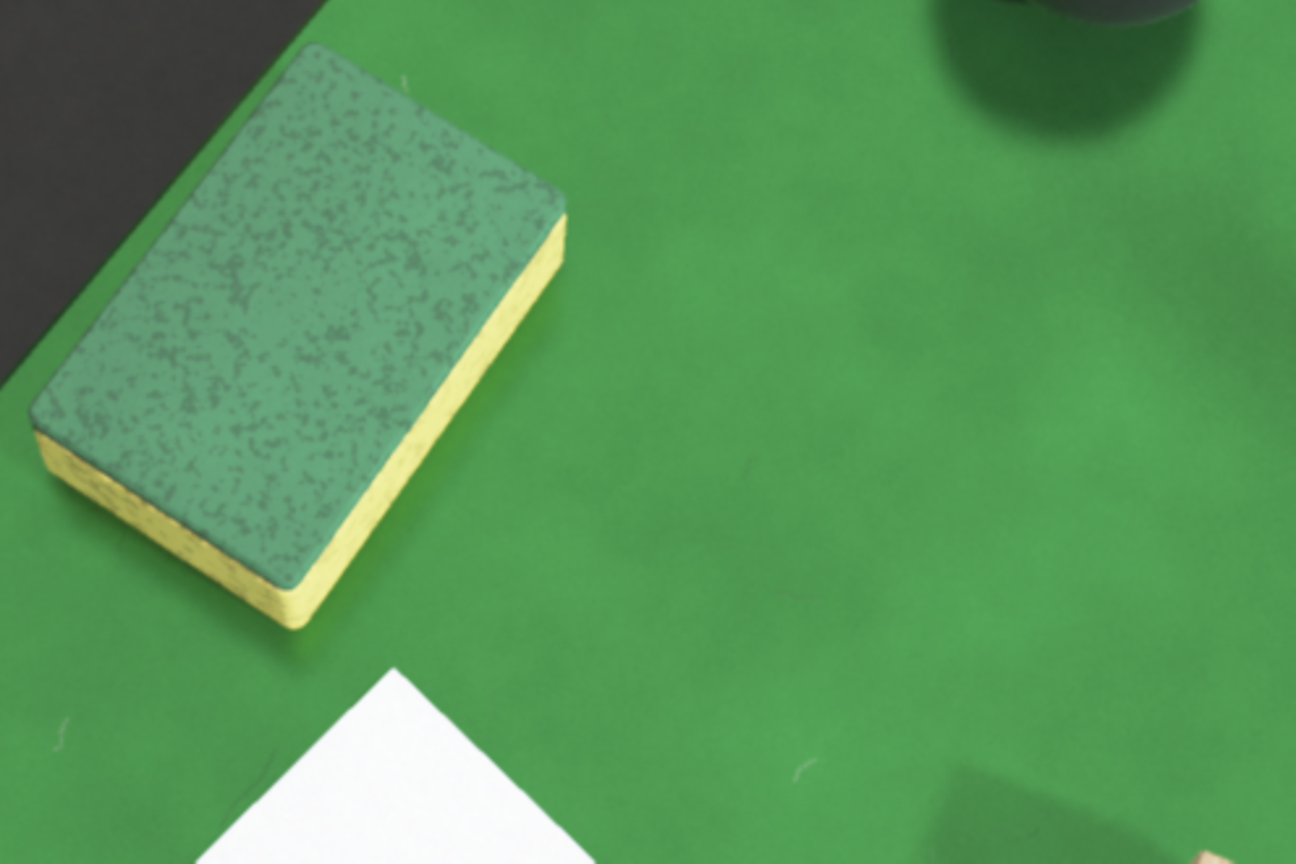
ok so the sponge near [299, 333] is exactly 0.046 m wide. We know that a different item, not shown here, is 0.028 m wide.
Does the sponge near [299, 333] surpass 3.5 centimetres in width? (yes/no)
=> yes
